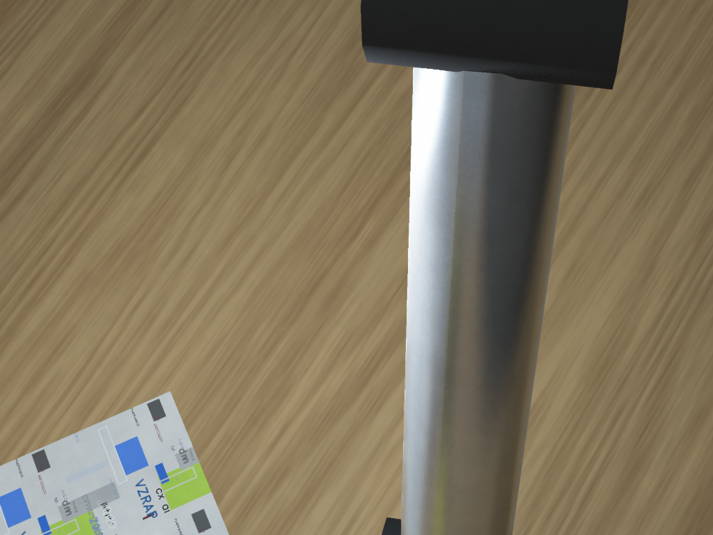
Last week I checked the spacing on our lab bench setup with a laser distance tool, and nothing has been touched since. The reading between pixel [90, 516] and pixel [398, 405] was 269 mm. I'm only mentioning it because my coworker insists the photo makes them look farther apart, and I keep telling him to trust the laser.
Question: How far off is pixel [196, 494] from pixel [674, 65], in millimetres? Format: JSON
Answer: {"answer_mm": 576}

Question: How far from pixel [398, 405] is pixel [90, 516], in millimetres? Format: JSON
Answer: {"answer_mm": 269}

